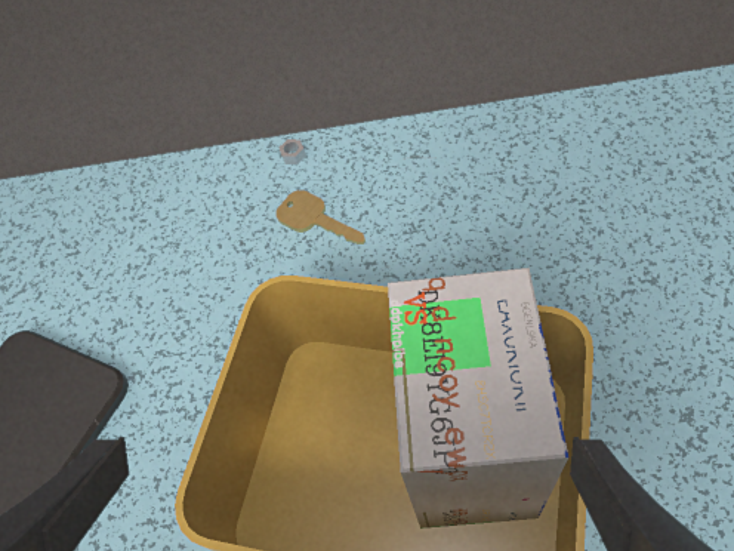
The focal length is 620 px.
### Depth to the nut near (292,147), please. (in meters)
0.362 m

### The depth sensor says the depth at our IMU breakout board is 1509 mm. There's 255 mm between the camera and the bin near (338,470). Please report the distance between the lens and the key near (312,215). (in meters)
0.328 m

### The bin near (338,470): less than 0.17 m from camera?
no

